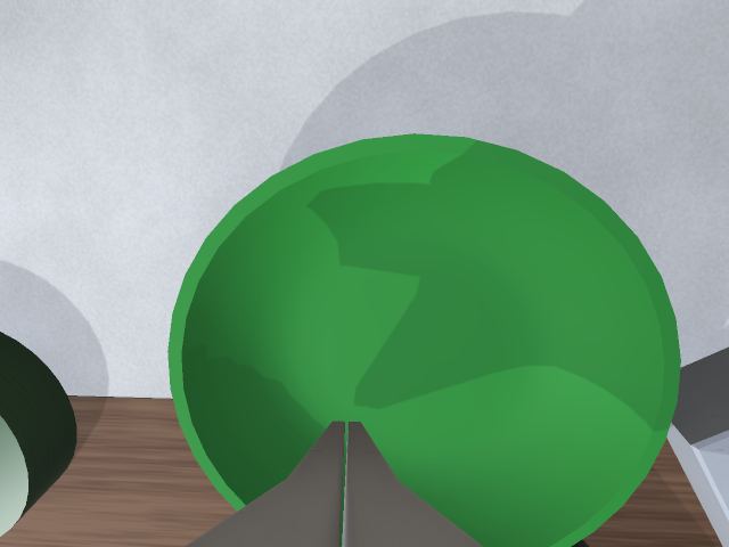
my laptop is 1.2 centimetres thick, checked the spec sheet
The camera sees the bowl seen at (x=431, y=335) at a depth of 12 centimetres.
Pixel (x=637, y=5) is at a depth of 10 centimetres.
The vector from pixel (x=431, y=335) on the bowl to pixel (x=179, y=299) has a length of 6 centimetres.
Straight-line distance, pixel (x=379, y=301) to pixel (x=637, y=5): 8 centimetres.
